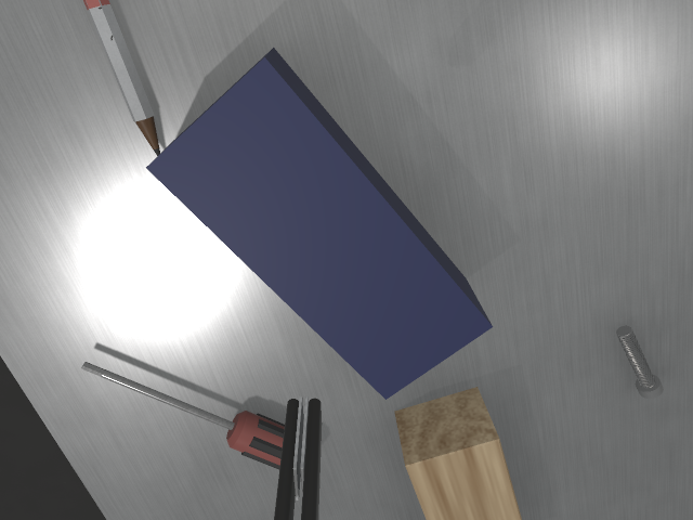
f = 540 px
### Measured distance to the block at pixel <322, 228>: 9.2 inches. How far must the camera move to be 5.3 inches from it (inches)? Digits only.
3.9

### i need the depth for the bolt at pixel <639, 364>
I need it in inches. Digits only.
12.8

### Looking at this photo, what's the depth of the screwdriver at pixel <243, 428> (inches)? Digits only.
12.5

